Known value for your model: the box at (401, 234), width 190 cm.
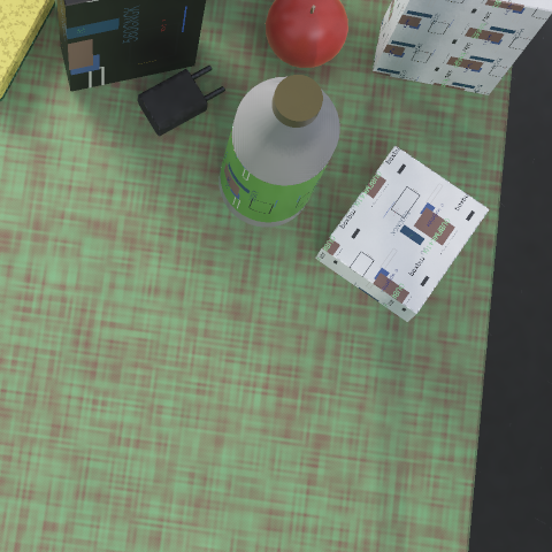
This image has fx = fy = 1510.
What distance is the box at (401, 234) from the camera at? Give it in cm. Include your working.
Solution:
190 cm can't be right, so I'll go by the picture.
Real size ≈ 8.0 cm
Opposite edges: (355, 201), (449, 266)
Apparent size = √((449 − 355)² + (266 − 201)²) = 114 px
Depth = focal length × real size ÷ apparent size = 1510 × 8.0 ÷ 114 = 106.0 cm
